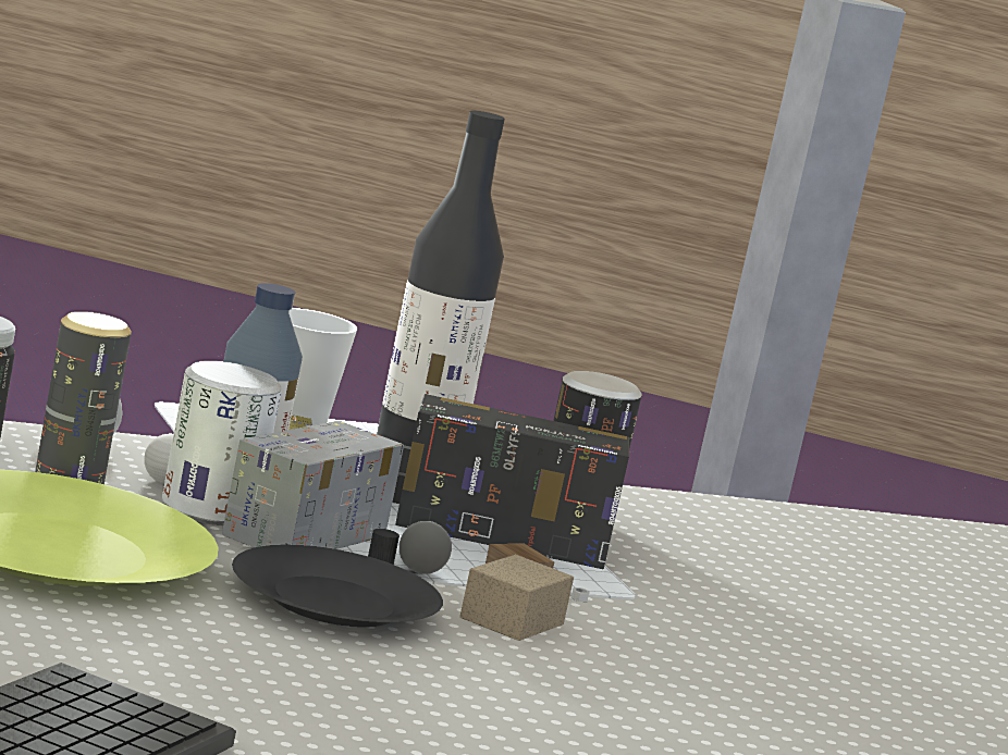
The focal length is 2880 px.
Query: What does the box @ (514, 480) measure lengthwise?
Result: 0.6 feet
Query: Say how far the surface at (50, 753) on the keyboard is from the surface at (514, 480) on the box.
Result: 2.2 feet
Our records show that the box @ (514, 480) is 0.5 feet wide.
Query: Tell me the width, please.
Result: 0.5 feet
